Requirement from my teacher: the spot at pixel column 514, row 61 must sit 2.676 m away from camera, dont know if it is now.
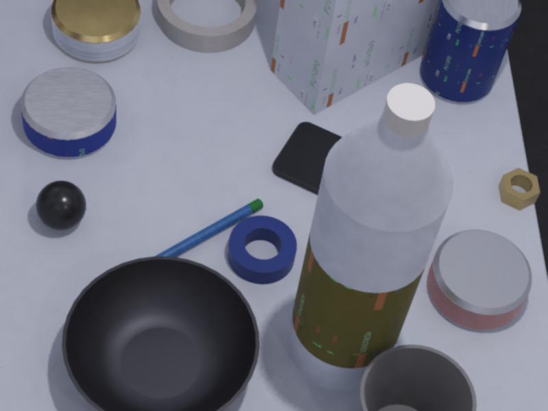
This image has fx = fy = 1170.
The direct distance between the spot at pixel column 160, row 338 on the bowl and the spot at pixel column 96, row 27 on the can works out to 0.323 m.
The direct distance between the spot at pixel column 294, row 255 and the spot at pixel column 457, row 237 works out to 0.141 m.
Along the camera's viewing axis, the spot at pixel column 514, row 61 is 2.482 m out.
